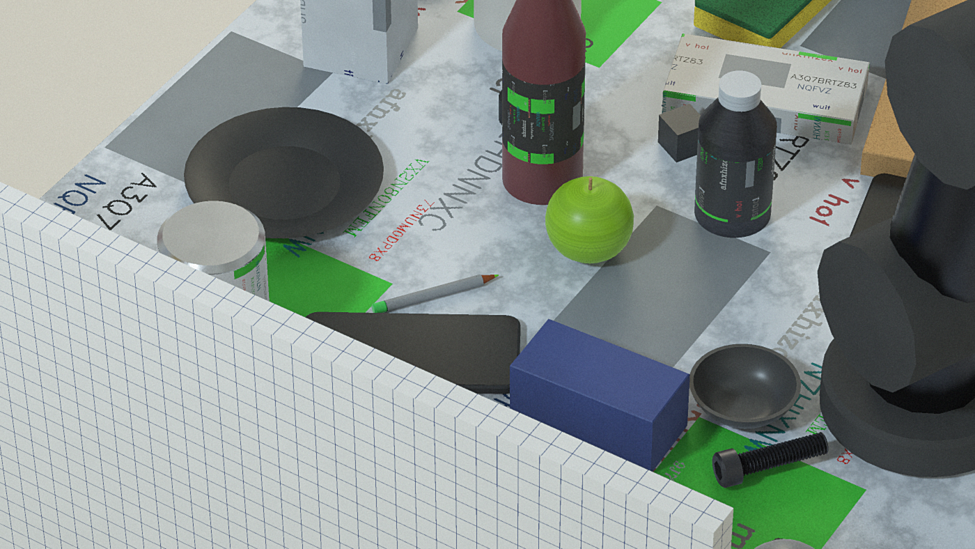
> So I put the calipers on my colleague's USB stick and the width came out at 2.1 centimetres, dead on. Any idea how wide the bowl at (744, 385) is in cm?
8
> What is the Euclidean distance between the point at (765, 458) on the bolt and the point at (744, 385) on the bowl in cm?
8
